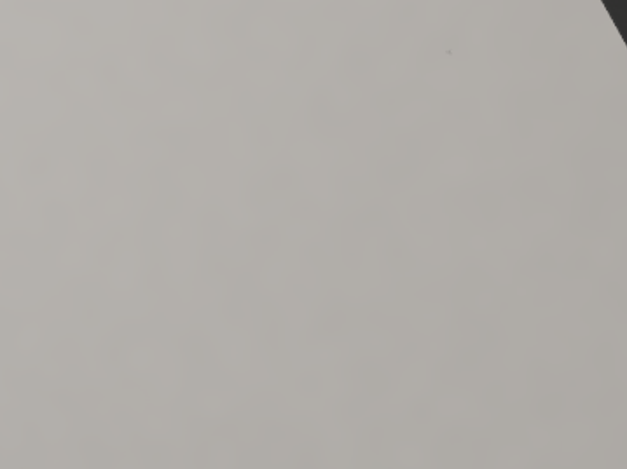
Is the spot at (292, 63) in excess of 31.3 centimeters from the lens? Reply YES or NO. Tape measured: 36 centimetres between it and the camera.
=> YES.
